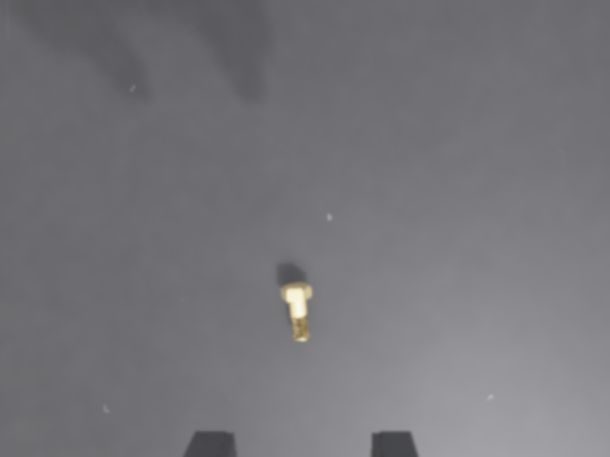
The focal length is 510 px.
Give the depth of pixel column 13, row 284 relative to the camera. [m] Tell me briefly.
0.263 m or so.
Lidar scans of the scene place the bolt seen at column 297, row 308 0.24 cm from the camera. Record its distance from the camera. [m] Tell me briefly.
0.24 cm can't be right. It looks like about 0.24 m.
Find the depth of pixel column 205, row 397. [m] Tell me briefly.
It's 0.264 m away.
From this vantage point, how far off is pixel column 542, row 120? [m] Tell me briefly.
It's roughly 0.226 m from the lens.
